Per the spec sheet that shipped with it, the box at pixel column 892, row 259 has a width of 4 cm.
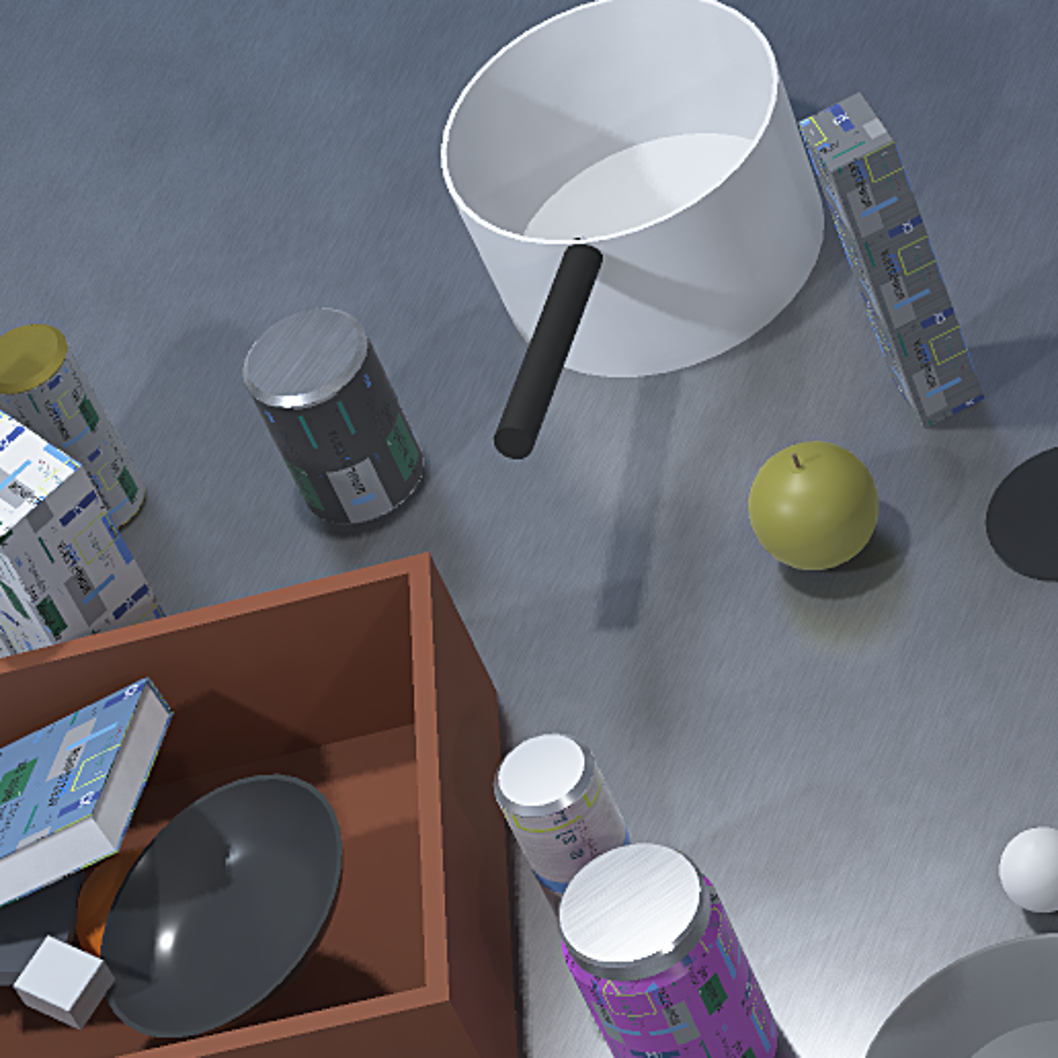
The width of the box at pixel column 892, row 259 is 4 cm.
